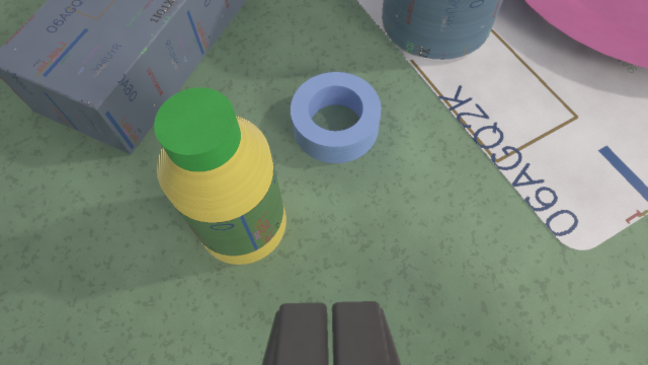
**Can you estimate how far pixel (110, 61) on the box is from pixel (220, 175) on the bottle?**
Looks like 12.4 cm.

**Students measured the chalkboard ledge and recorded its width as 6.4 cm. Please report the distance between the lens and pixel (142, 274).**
Approximately 25.7 cm.

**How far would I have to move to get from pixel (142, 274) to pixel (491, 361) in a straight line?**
Just about 18.4 cm.

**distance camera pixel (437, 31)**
Maybe 28.9 cm.

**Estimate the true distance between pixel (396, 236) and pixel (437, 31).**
About 12.6 cm, straight-line.

